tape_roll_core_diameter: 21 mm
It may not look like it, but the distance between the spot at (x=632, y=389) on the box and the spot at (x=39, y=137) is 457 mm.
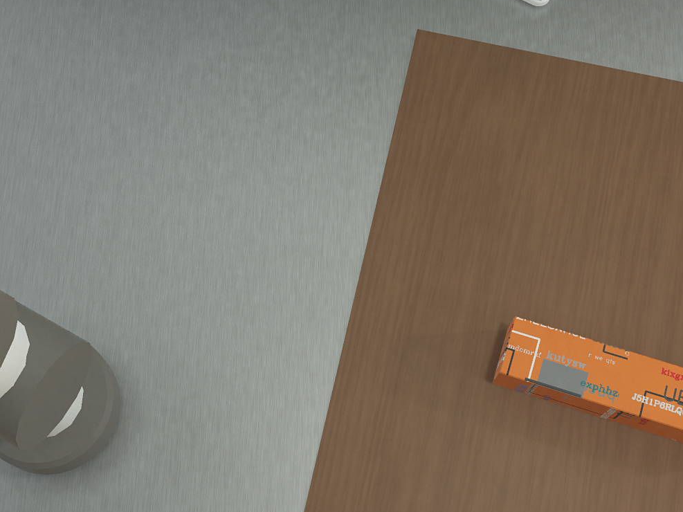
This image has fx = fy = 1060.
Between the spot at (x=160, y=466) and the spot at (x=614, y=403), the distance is 300 mm.
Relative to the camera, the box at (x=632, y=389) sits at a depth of 688 mm.
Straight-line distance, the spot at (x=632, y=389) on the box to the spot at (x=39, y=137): 457 mm.
